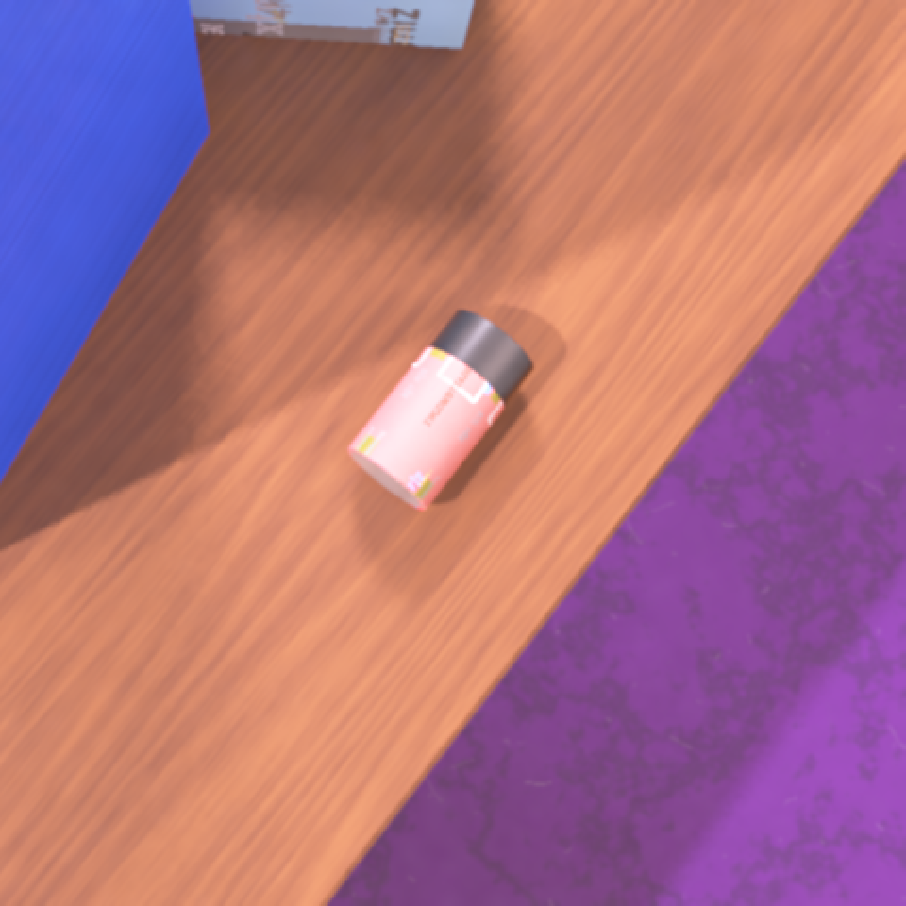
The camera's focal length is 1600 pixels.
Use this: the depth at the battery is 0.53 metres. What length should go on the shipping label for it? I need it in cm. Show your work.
Distance from the camera = 53.0 cm (your figure)
Edges: (382, 484), (501, 331)
Apparent size = √((501 - 382)² + (484 - 331)²) = 194 px
Real size = distance from the camera × apparent size / focal length = 53.0 × 194 / 1600 = 6.4 cm
